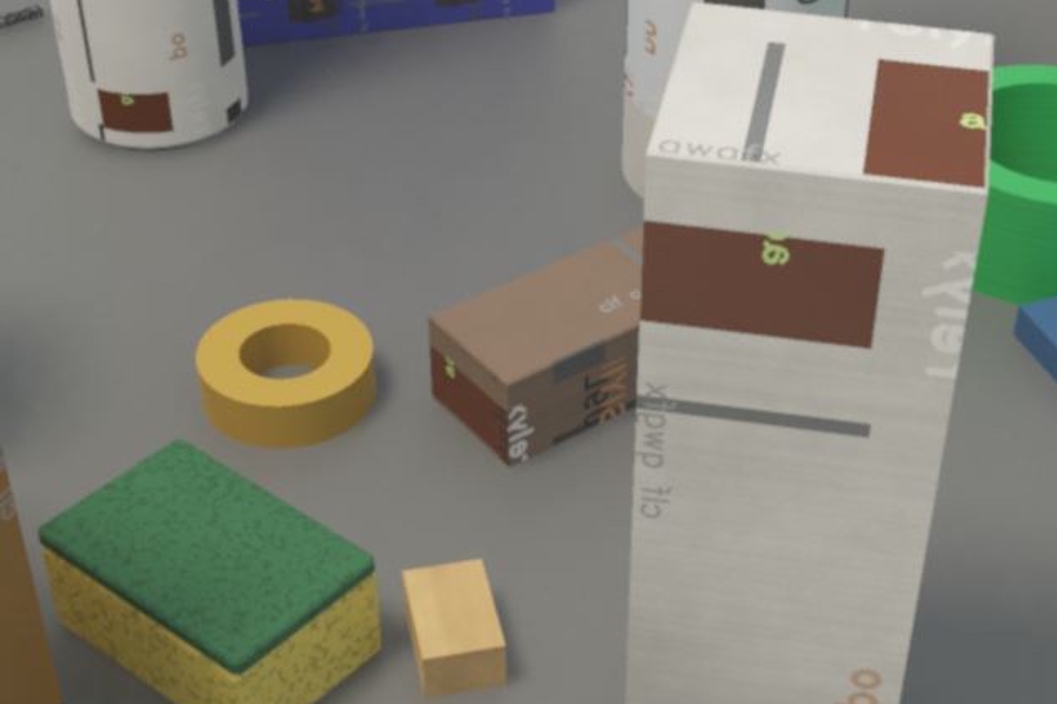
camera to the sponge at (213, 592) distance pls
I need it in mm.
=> Approx. 548mm
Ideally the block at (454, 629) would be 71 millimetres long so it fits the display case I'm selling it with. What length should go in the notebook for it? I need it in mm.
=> Approx. 41mm
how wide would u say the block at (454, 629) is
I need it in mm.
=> Approx. 26mm
